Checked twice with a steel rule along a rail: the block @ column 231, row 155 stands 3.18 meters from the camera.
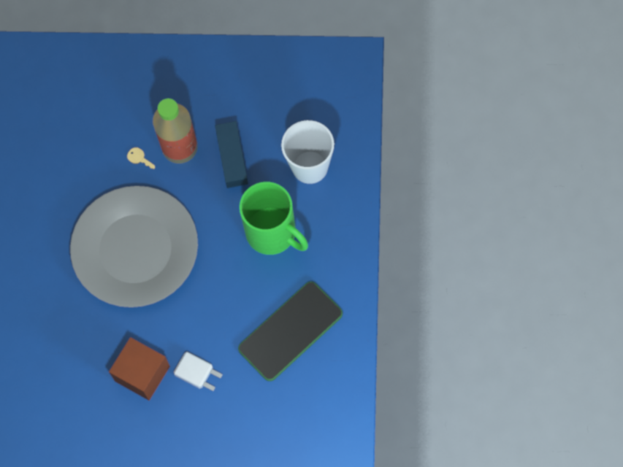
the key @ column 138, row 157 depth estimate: 3.22 meters
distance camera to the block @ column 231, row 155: 3.18 meters
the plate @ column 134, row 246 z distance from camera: 3.15 meters
